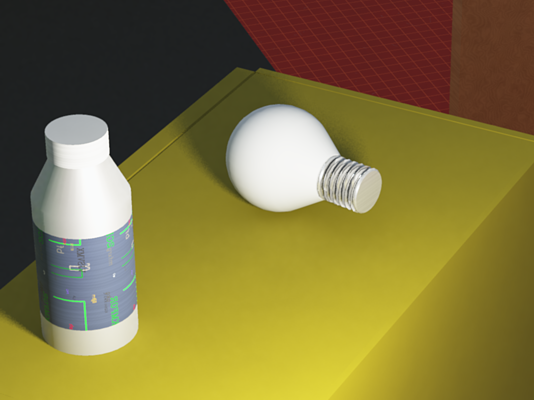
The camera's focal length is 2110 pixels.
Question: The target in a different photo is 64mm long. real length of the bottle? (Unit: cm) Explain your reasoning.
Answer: Distance from the camera ≈ 103.7 cm
Edge pixels: (75, 114), (91, 355)
Apparent size = √((91 - 75)² + (355 - 114)²) = 242 px
Physical size = distance from the camera × apparent size / focal length = 103.7 × 242 / 2110 = 11.9 cm
